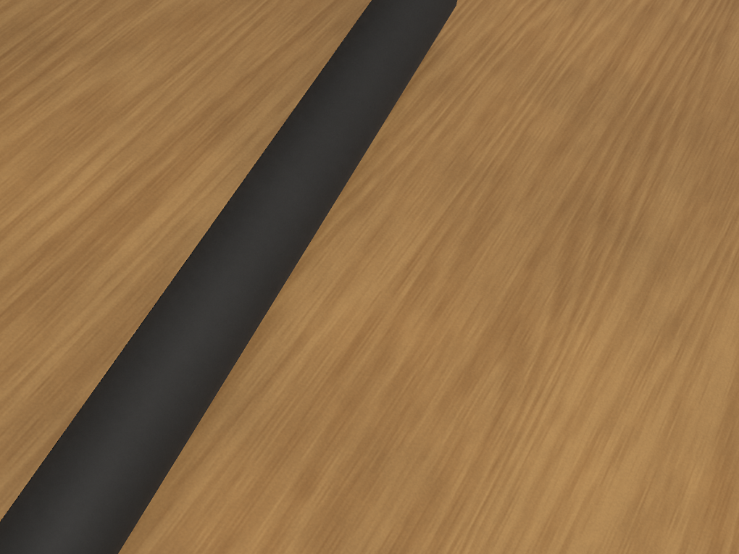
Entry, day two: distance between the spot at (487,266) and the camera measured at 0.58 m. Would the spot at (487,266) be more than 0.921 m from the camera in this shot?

No

